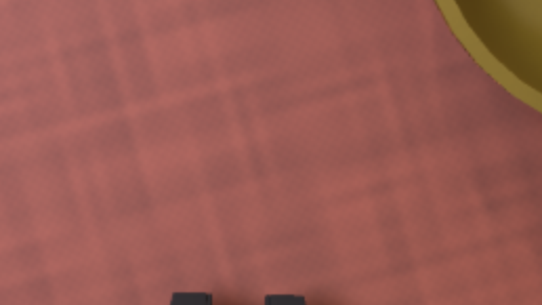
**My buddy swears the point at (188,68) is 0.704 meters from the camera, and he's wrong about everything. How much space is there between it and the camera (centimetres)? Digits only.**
18.6

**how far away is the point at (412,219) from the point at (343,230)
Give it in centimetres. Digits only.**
1.5

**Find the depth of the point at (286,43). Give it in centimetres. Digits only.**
18.7

